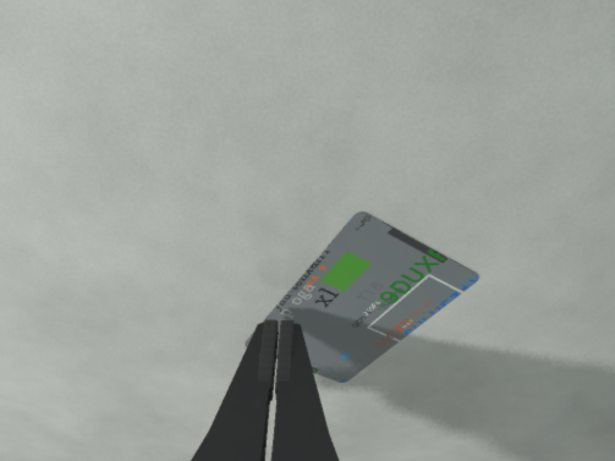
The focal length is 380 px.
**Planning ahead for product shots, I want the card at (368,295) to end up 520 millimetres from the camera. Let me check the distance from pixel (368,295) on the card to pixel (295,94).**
around 79 millimetres

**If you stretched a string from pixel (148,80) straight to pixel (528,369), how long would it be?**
around 188 millimetres

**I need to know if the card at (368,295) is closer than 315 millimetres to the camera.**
yes

